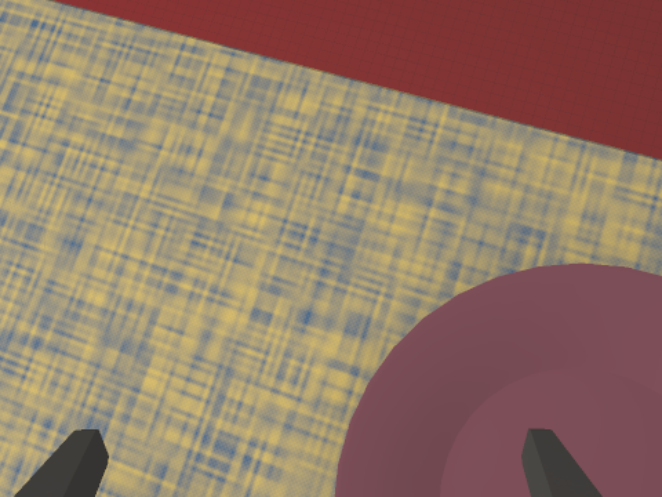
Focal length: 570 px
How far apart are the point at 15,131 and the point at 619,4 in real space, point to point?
Around 1.075m
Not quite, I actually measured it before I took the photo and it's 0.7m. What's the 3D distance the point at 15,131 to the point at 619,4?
0.7m
